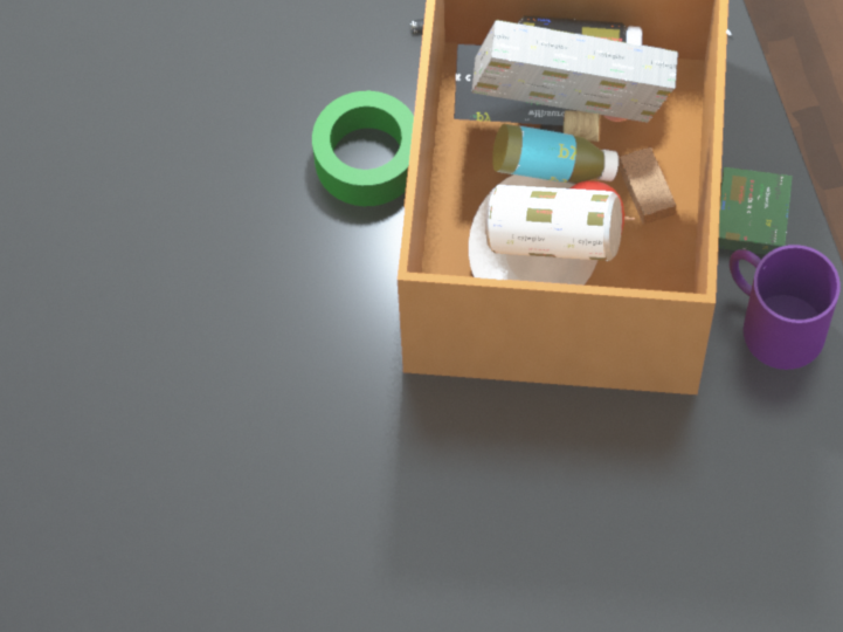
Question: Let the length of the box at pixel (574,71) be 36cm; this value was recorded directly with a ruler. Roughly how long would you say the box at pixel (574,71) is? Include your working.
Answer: Physical span = 36.0 cm (your figure)
No estimate is needed, so the answer is 36.0 cm.
